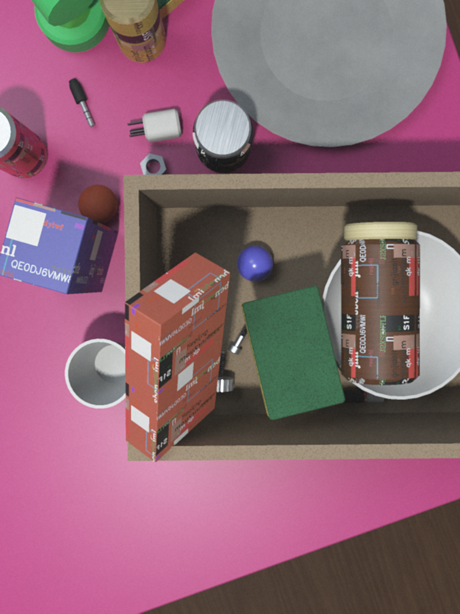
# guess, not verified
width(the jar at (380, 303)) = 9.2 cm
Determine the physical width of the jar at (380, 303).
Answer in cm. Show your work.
Distance from the camera ≈ 70.4 cm
Endpoints: (341, 303), (419, 303)
Apparent size = 419 - 341 = 78 px
Focal length ≈ 760 px
Physical size = distance from the camera * apparent size / focal length = 70.4 * 78 / 760 = 7.2 cm
